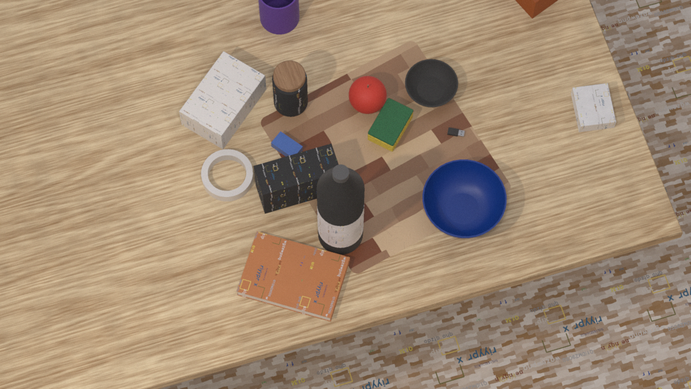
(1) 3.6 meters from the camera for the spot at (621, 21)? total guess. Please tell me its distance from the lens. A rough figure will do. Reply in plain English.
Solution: Roughly 4.7 meters from the viewpoint.
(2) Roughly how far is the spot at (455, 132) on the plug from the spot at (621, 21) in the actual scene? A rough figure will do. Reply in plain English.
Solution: Close to 1.2 meters.
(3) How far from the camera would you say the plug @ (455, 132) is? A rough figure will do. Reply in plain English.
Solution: 3.6 meters from the camera.
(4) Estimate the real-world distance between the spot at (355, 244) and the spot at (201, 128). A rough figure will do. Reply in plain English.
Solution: Around 0.4 meters, point to point.
